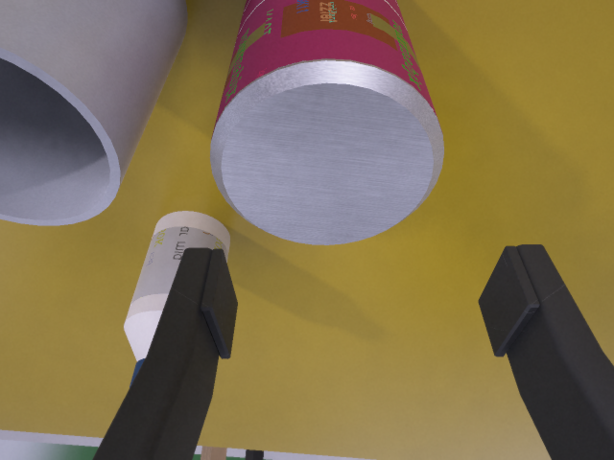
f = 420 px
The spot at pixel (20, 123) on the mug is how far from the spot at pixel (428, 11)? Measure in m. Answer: I'd say 0.185 meters.
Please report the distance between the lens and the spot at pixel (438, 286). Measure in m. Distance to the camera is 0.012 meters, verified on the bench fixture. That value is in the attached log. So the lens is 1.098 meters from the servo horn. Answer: I think there's been a mix-up: it looks like 0.375 meters, not 0.012 meters.
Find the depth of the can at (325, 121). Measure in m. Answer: Roughly 0.118 meters.
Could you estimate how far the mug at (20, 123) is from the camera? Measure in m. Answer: I'd say 0.171 meters.
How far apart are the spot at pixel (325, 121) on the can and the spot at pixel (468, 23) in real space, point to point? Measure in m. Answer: 0.133 meters
